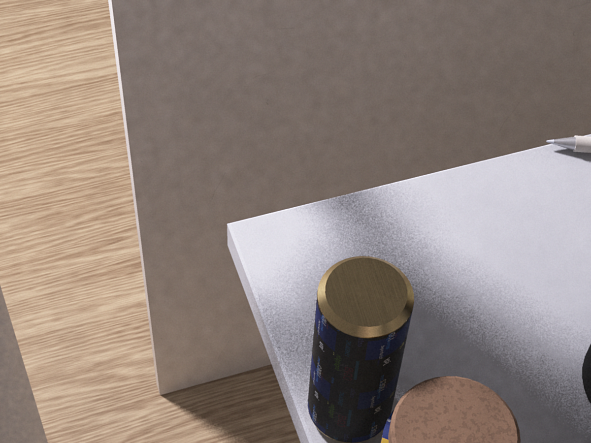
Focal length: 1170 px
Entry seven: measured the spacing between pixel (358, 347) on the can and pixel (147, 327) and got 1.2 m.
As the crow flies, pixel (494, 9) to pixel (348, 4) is 0.186 m.
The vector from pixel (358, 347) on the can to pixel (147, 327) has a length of 1.2 m.
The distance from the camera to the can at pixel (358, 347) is 0.642 m.
